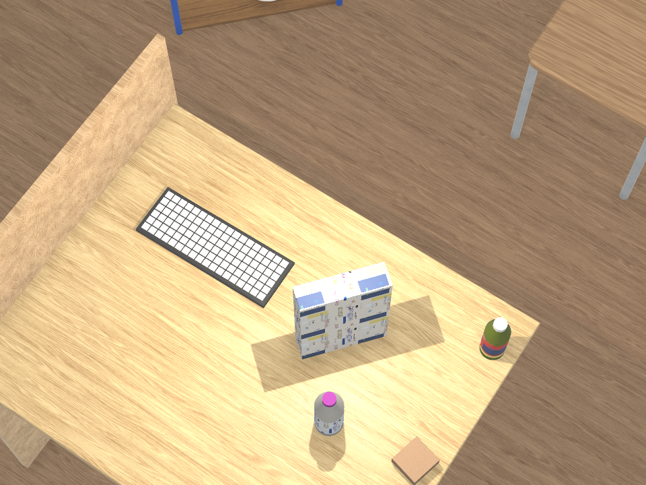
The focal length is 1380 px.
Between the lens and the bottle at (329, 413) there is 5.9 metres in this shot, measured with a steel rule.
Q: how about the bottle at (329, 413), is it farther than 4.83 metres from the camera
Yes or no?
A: yes
